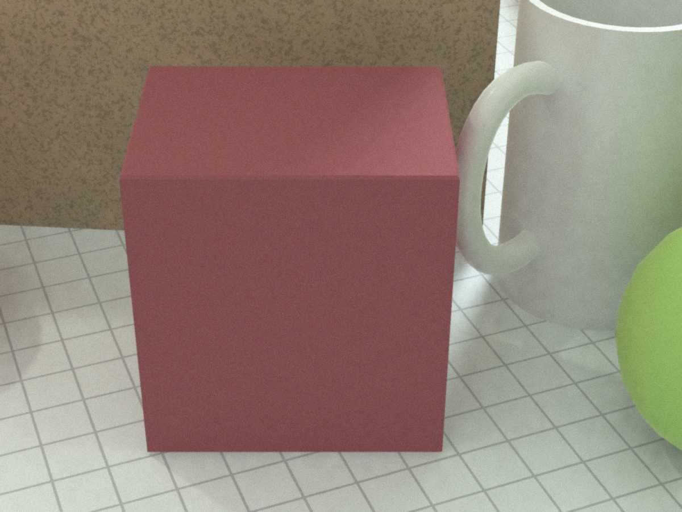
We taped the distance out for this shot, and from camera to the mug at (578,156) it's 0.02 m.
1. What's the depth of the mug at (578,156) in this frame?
I think there's been a mix-up: it looks like 0.408 m, not 0.02 m.
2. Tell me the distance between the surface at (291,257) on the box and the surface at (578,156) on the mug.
0.11 m
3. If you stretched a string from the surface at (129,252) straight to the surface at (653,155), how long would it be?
0.167 m
